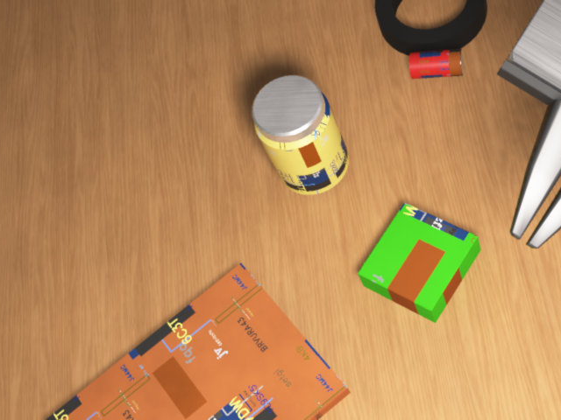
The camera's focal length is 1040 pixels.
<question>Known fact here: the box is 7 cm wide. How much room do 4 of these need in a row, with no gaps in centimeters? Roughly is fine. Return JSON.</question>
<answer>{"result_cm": 28}</answer>
